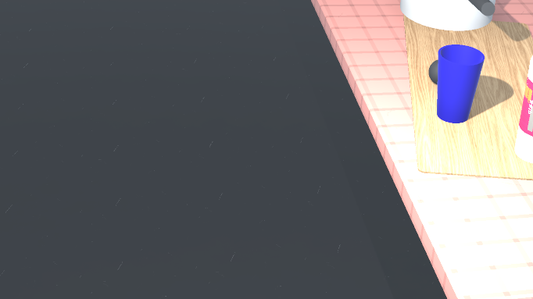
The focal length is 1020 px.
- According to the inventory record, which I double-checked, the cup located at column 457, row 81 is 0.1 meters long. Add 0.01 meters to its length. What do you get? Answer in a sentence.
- Going by the figure you gave, it's 0.11 meters.
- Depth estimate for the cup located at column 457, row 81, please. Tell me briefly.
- 1.26 meters.
